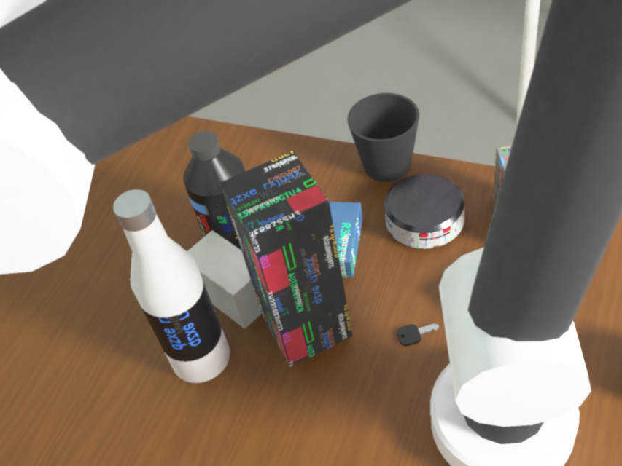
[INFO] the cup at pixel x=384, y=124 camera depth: 37.1 inches
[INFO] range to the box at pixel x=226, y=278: 31.3 inches
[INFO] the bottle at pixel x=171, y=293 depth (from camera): 27 inches
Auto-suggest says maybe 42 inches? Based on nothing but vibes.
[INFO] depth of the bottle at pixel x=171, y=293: 27 inches
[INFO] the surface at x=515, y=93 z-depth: 79.3 inches
